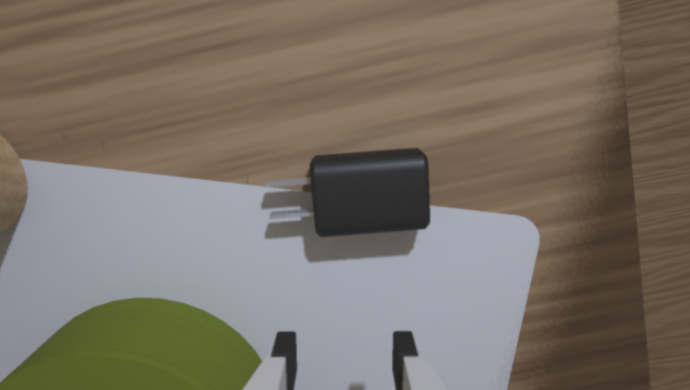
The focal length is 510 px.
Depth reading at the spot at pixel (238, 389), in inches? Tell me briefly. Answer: Maybe 7.7 inches.
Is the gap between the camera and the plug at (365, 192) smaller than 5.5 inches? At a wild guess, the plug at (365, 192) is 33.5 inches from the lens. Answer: no
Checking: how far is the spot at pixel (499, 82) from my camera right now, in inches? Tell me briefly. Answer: 8 inches from the camera.
